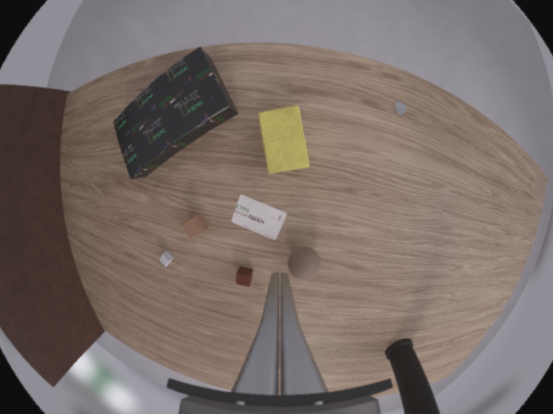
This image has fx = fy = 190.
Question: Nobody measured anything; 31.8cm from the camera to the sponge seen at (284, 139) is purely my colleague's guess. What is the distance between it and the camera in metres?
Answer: 0.263

